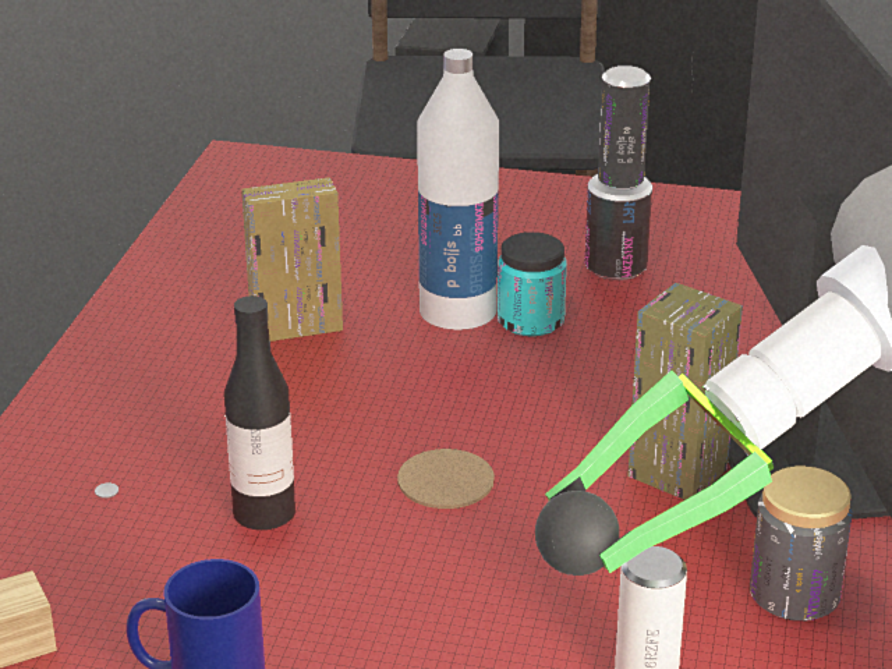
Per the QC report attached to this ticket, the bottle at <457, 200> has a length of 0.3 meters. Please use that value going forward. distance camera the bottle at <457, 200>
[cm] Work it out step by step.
True span ≈ 30.0 cm (given)
Edge pixels: (457, 49), (457, 328)
Span in pixels = 328 − 49 = 279 px
Focal length ≈ 1860 px
Depth = focal length × true span ÷ span in pixels = 1860 × 30.0 ÷ 279 = 200.0 cm
